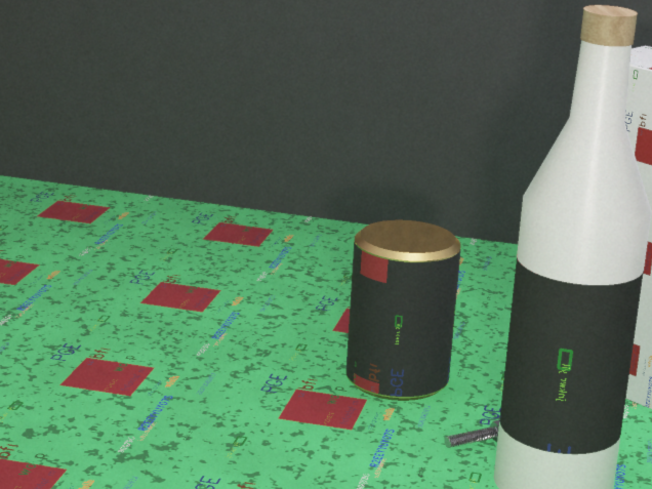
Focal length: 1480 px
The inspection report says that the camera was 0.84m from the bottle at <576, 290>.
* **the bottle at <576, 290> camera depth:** 0.84m
